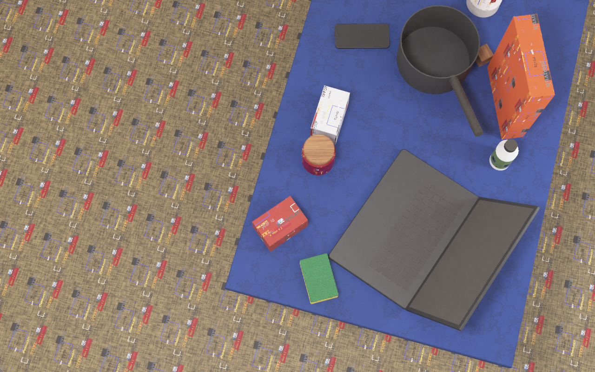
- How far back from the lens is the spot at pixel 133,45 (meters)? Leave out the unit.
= 3.08
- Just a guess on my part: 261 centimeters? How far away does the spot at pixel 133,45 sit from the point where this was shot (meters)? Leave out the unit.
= 3.08
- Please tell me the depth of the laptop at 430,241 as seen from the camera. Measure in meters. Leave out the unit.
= 2.21
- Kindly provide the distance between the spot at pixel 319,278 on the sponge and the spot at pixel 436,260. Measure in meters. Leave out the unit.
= 0.29
